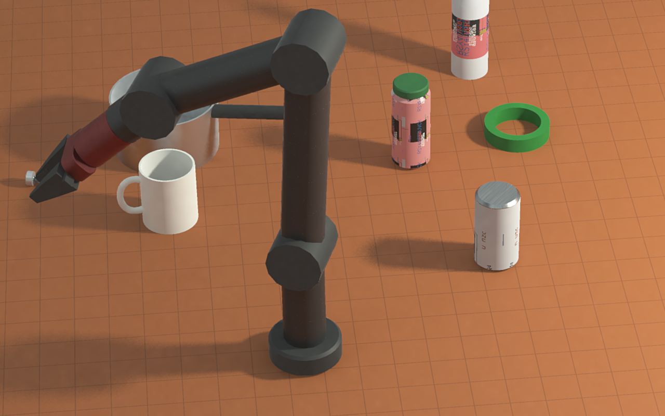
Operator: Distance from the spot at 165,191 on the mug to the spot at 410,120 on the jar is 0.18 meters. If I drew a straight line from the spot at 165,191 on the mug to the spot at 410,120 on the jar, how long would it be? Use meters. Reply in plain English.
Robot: 0.18 meters
